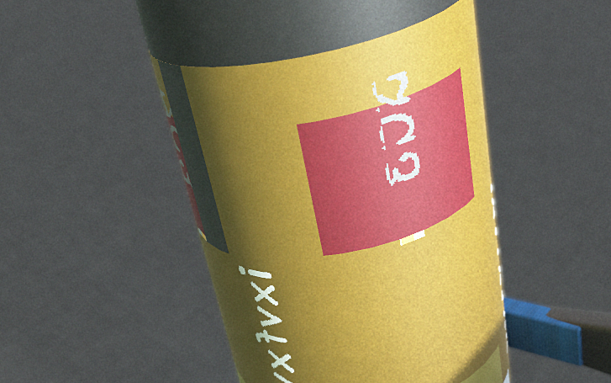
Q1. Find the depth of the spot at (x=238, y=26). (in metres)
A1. I'd say 0.171 meters.

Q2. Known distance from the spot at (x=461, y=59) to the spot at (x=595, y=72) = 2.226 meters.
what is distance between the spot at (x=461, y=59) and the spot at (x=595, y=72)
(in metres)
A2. 2.226 meters

